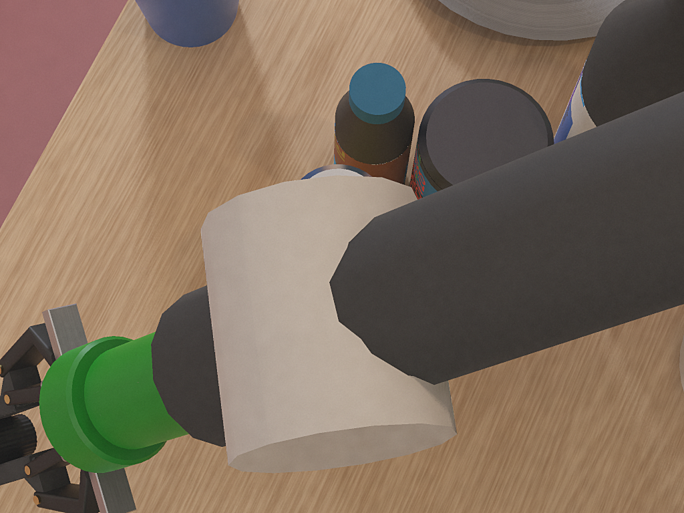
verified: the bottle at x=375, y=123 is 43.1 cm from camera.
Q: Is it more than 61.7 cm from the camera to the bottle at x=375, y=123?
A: no
